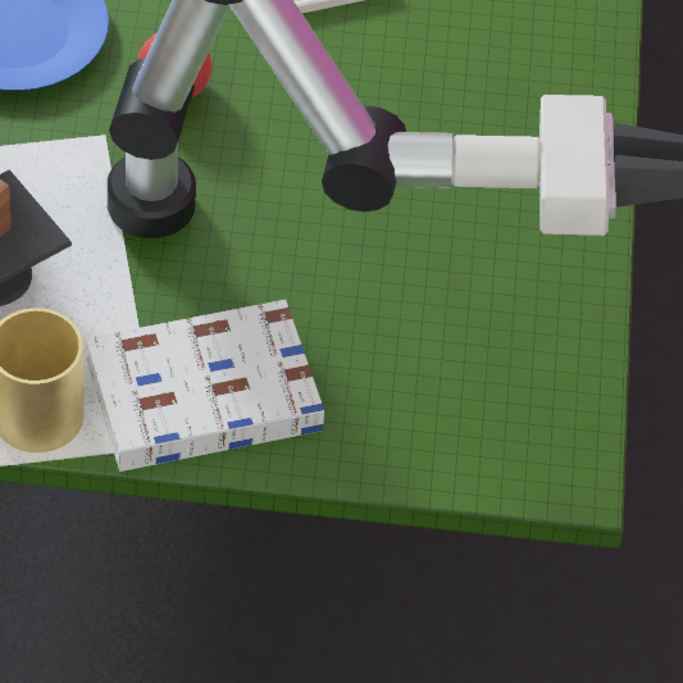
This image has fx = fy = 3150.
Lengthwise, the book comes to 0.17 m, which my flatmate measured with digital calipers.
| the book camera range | 2.52 m |
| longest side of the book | 0.17 m |
